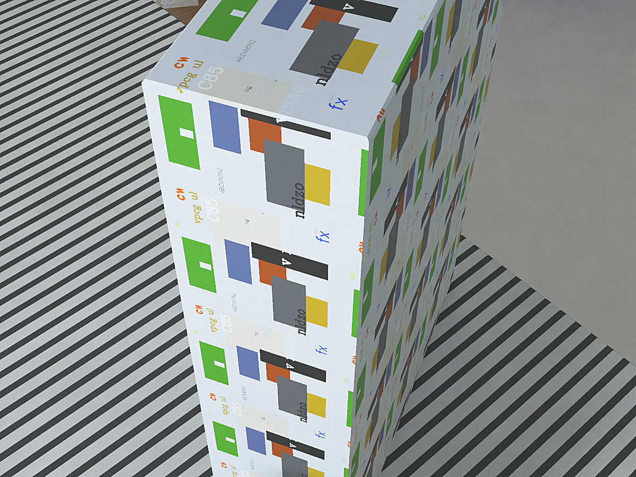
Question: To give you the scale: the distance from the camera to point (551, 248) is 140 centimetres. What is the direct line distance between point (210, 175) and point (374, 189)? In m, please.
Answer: around 0.043 m

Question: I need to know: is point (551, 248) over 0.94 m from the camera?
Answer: yes

